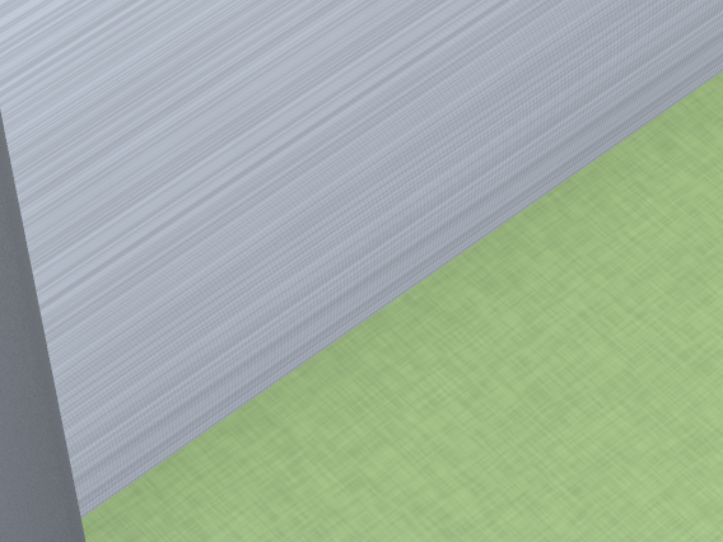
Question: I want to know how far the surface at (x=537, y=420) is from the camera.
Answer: 115.2 cm

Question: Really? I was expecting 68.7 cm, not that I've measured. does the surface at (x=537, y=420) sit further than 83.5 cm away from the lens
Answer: Yes

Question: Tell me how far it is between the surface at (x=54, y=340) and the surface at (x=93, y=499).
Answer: 9.6 cm

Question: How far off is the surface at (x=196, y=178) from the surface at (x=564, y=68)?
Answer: 17.7 cm

